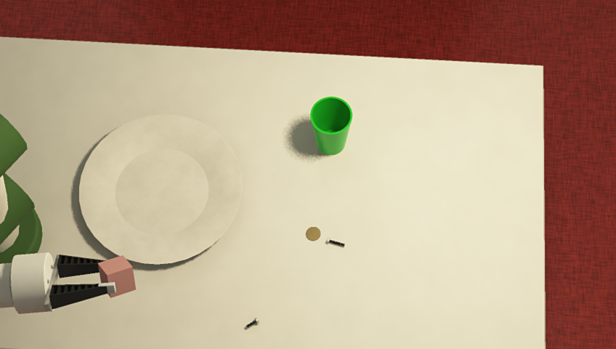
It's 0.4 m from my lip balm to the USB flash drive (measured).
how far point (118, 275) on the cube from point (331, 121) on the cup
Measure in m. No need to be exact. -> 0.6
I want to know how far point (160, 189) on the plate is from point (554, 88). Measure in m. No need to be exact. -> 1.3
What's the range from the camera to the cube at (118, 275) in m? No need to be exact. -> 1.6
